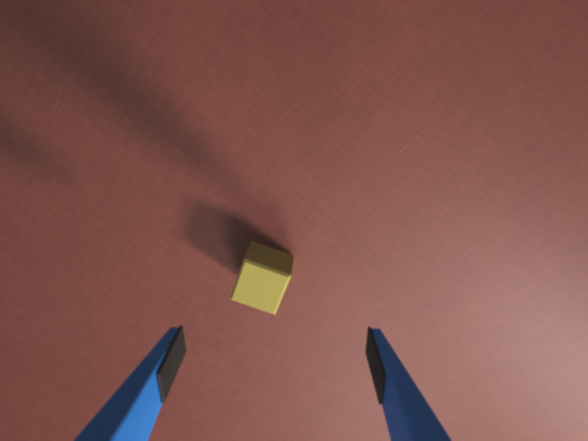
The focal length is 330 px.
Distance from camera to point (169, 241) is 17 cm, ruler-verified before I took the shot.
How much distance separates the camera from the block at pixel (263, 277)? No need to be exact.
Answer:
Around 15 cm
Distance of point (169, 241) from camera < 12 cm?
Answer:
No
